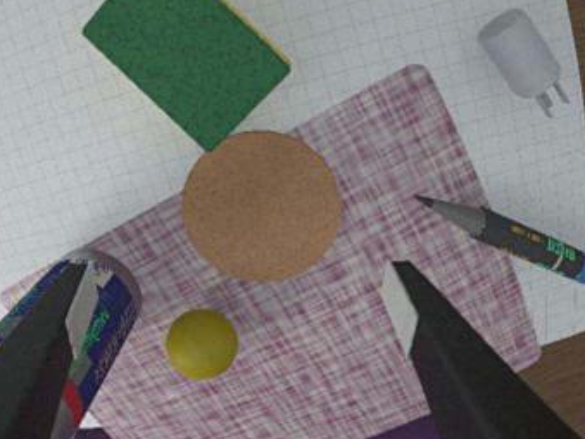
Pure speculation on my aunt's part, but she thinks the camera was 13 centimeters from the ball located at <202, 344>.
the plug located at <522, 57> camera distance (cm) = 23
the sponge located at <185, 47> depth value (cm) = 23
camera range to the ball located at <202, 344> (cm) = 28
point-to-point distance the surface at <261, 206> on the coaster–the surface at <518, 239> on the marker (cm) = 15
